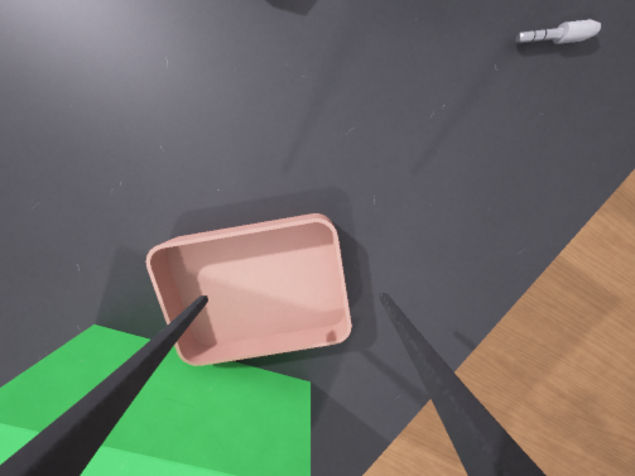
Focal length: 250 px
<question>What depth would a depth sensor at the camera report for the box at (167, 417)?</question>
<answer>Around 17.3 centimetres</answer>
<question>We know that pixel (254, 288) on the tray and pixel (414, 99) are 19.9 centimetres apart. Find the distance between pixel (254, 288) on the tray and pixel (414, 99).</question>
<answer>19.9 centimetres</answer>
